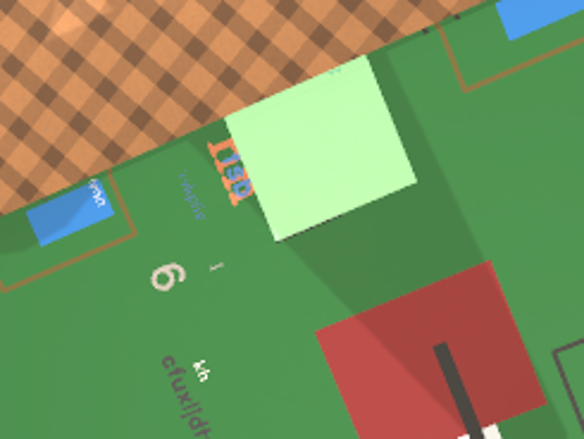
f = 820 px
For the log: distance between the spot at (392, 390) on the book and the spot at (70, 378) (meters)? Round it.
Around 0.05 metres.
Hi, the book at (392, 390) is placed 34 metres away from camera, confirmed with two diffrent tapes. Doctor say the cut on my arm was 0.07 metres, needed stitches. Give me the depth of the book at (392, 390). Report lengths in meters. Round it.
About 0.12 metres, going by the photo. Is 34 metres a typo?
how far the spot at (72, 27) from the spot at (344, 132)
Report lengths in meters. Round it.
Around 0.06 metres.
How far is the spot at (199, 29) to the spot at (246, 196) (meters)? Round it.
Around 0.05 metres.
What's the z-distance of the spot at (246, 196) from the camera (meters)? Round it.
Around 0.12 metres.
